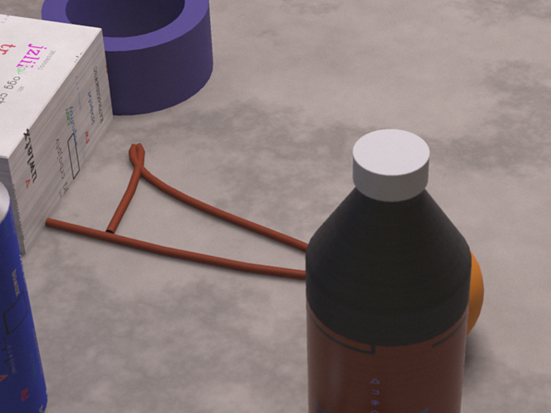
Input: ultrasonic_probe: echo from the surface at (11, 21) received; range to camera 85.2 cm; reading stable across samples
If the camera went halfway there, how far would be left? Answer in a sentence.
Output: Going by the figure you gave, it's 42.6 cm.
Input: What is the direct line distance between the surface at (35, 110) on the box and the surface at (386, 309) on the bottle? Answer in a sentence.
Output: It comes to 29.4 cm.
